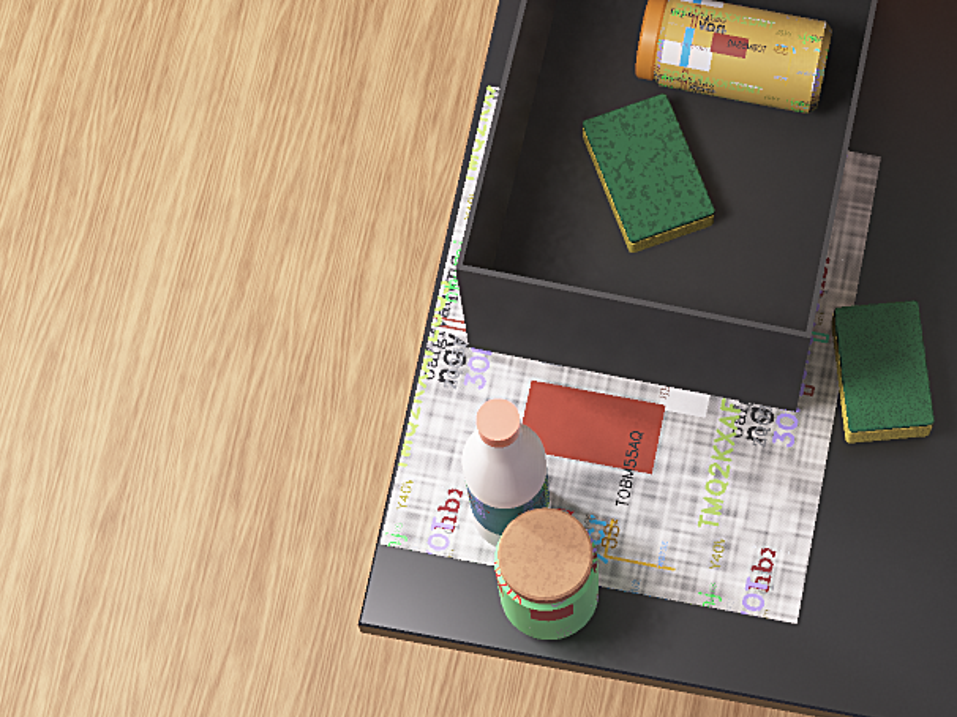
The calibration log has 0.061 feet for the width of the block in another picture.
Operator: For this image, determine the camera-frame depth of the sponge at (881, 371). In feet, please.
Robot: 6.6
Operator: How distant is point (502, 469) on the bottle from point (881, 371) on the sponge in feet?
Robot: 1.1
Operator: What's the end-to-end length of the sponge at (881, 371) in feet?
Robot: 0.3
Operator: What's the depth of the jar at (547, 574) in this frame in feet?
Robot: 6.1
